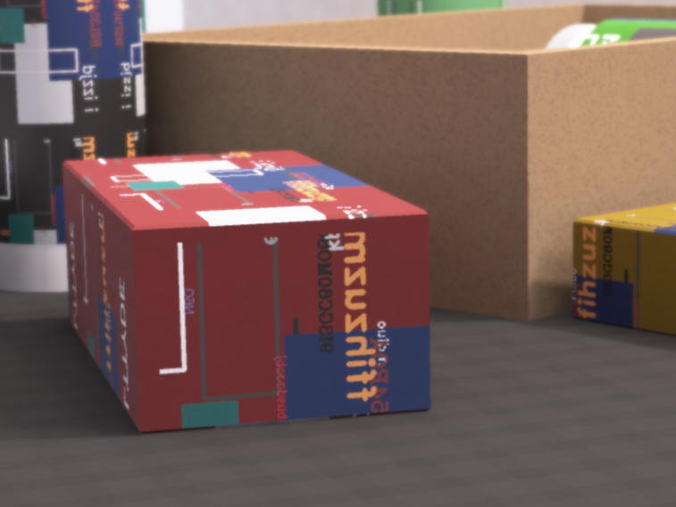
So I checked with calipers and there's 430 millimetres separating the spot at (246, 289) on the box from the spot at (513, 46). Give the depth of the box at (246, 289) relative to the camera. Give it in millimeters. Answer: Approximately 443 millimetres
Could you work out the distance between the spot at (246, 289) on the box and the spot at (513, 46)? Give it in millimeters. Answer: 430 millimetres
